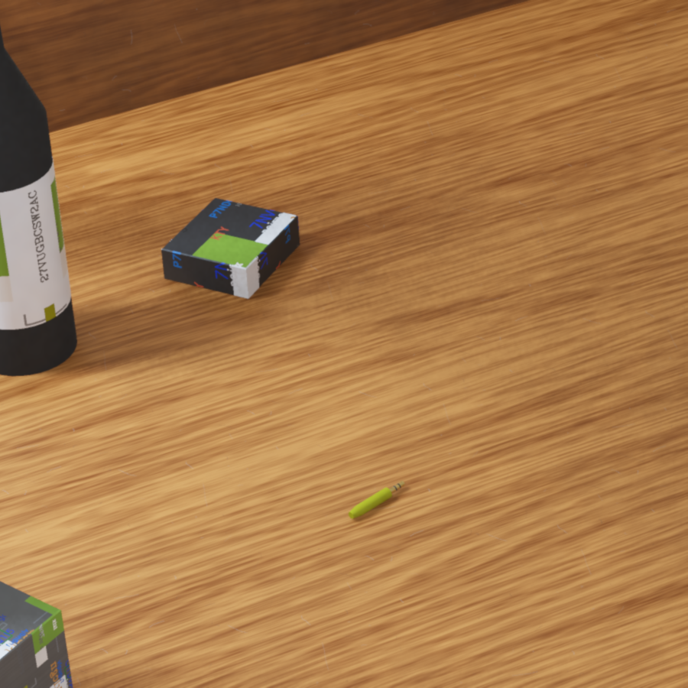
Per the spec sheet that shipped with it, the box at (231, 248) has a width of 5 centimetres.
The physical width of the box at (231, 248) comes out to 5 centimetres.
